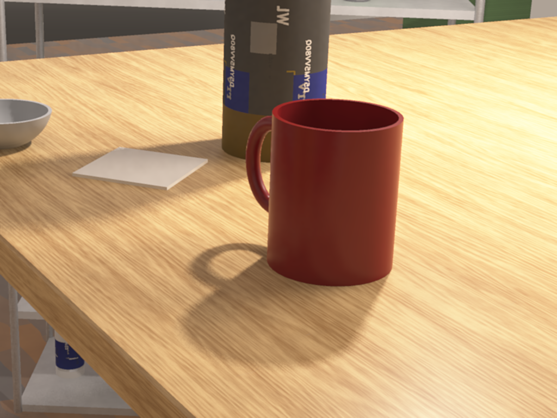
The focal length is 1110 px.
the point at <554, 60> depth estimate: 53.9 inches
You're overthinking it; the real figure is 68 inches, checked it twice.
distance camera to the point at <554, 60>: 68 inches
